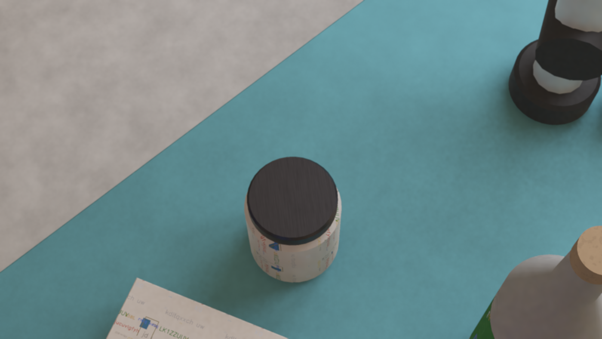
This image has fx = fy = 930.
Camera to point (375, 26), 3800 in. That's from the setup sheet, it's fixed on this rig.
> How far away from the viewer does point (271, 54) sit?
71.8 in
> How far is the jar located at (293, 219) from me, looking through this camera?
29.4 in
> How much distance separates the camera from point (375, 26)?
It looks closer to 37.4 in, so I'd double-check that 3800 in.
